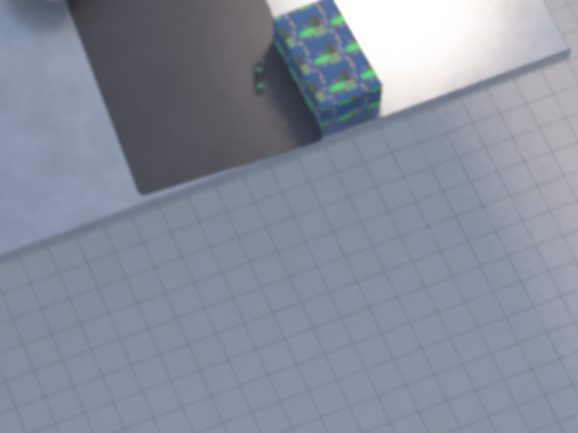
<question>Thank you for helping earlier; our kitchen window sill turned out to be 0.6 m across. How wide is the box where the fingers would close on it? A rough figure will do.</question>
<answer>roughly 0.1 m</answer>
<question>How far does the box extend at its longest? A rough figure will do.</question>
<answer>roughly 0.2 m</answer>
